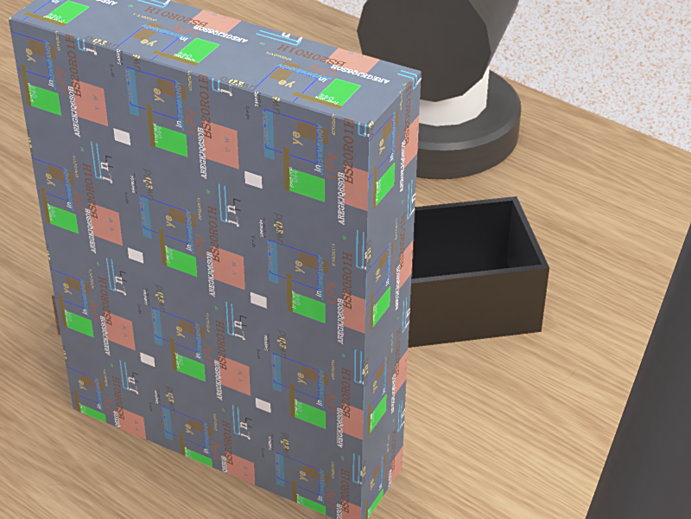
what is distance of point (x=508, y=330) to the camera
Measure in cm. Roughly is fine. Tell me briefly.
In camera coordinates, point (x=508, y=330) has a depth of 97 cm.
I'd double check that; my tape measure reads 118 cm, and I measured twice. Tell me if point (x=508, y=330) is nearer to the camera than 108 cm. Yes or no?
No.
